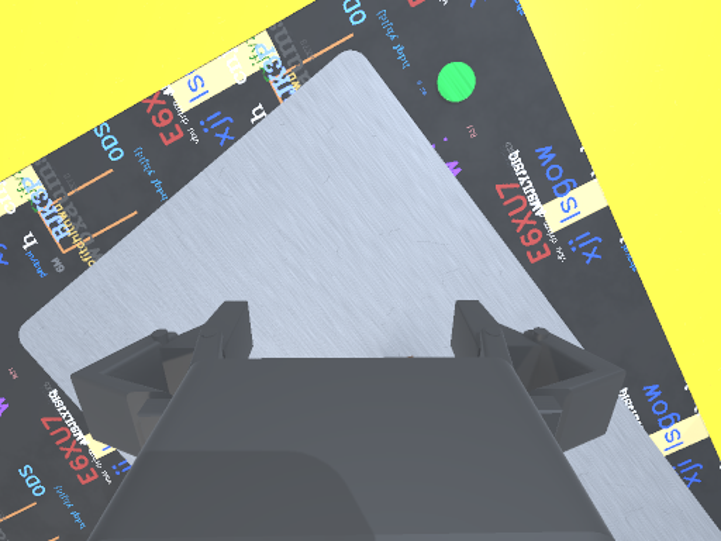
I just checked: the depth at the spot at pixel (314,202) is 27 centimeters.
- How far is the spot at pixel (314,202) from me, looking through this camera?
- 27 centimeters
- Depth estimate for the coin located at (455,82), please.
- 25.7 centimeters
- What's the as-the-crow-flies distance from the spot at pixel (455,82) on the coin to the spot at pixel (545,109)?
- 6.2 centimeters
